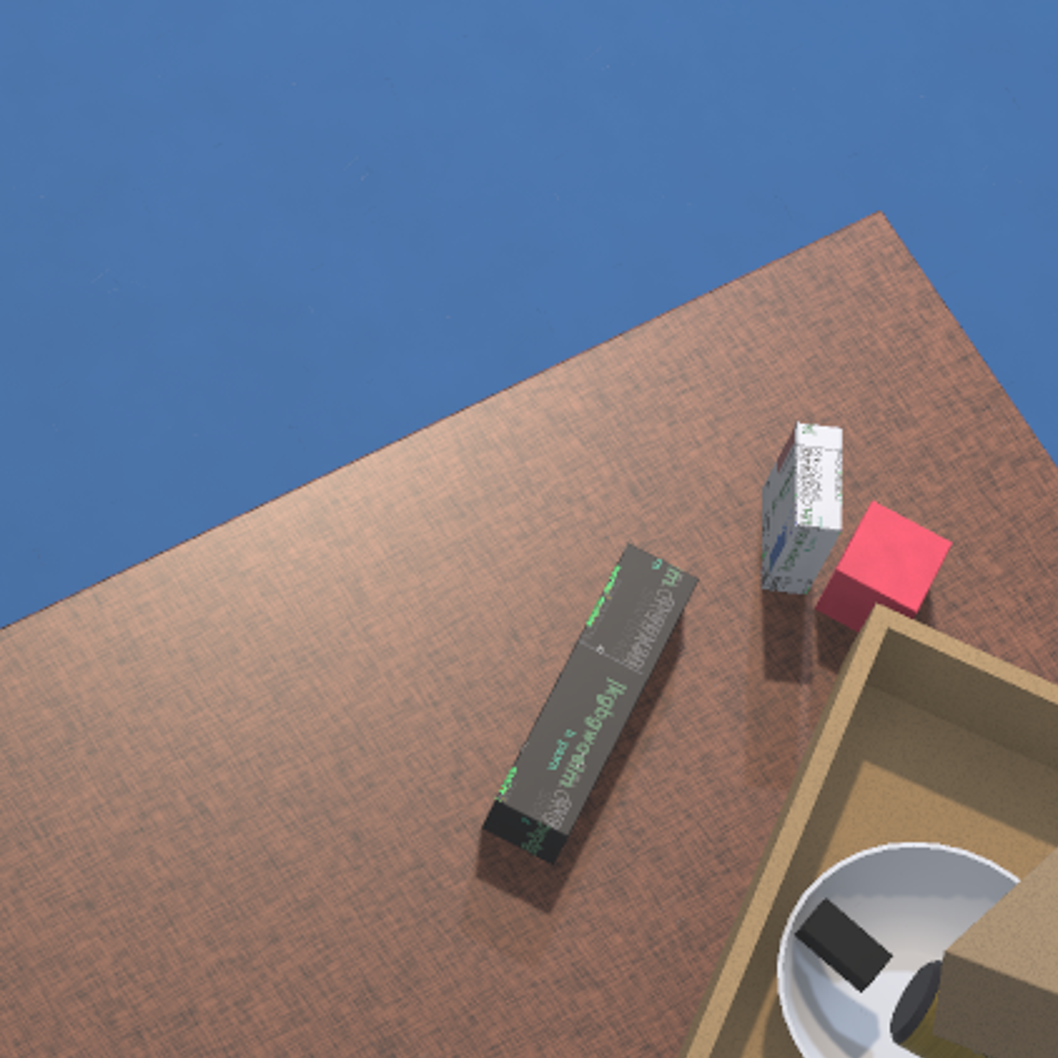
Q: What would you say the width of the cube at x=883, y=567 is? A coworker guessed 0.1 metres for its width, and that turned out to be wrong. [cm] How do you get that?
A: Distance from the camera ≈ 389.6 cm
Opposite edges: (842, 554), (924, 597)
Span in pixels = √((924 - 842)² + (597 - 554)²) = 93 px
Focal length ≈ 6700 px
Actual span = distance from the camera × span in pixels / focal length = 389.6 × 93 / 6700 = 5.4 cm
